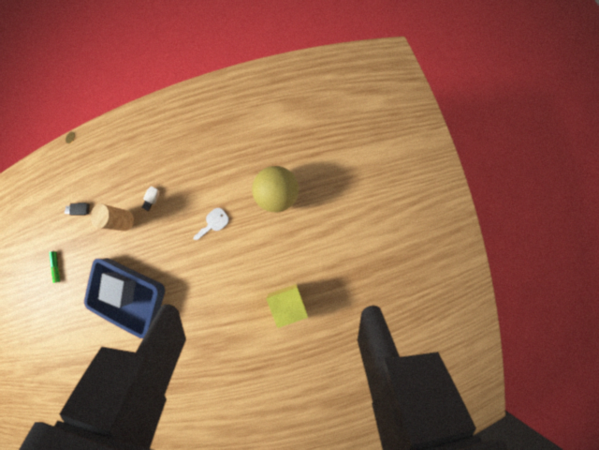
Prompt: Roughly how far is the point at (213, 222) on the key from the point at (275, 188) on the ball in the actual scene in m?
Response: A string stretched from the point at (213, 222) on the key to the point at (275, 188) on the ball would measure 0.104 m.

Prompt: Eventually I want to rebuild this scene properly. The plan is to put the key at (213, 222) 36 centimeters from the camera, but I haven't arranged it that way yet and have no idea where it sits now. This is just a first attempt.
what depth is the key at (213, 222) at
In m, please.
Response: The camera is separated from the key at (213, 222) by 0.378 m.

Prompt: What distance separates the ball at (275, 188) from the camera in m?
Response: Relative to the camera, the ball at (275, 188) sits at a depth of 0.332 m.

